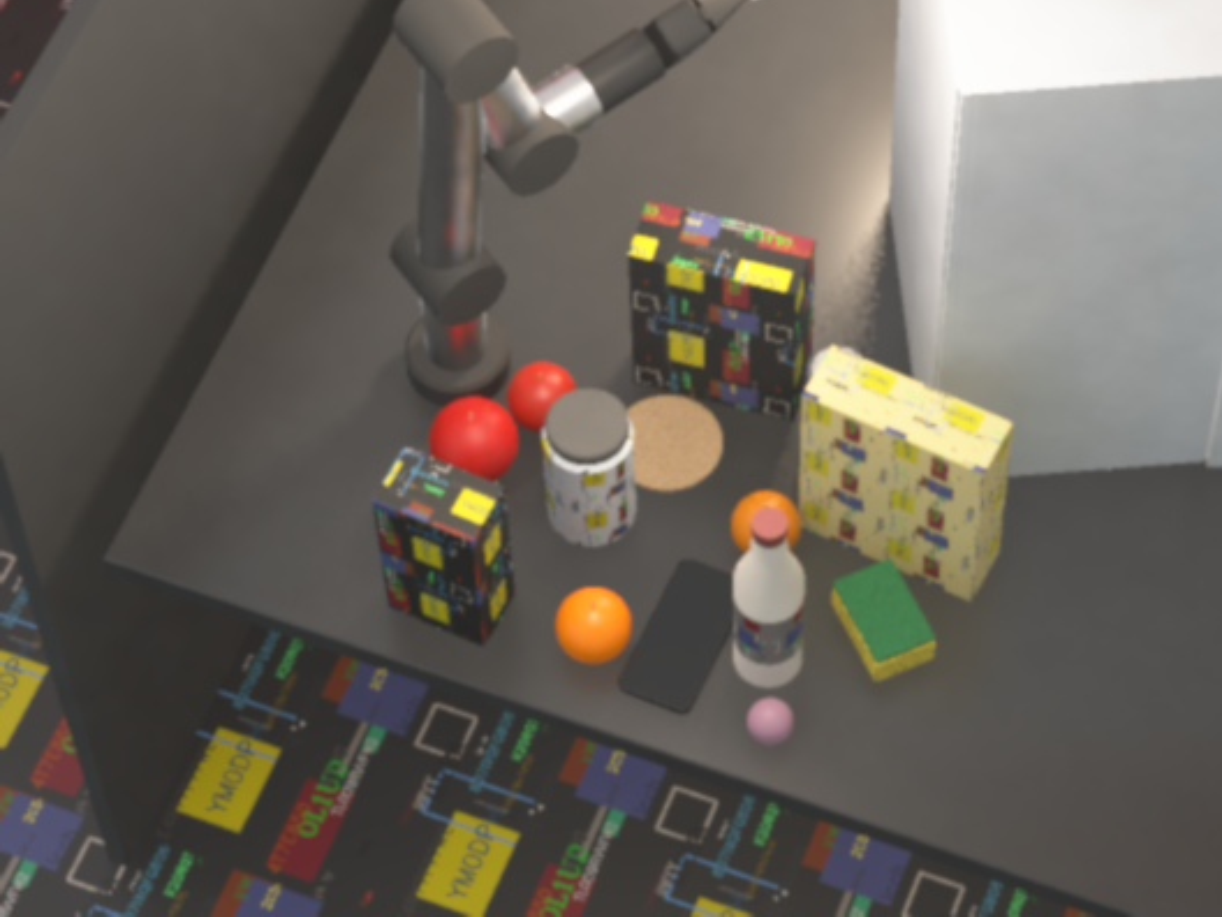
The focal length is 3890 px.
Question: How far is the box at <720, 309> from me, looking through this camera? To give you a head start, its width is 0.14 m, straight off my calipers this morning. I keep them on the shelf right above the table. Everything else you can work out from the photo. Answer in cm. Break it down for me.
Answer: True span ≈ 14.0 cm, as given
Opposite edges: (629, 289), (810, 331)
Apparent span = √((810 − 629)² + (331 − 289)²) = 186 px
Distance from the camera = focal length × true span / apparent span = 3890 × 14.0 / 186 = 292.8 cm
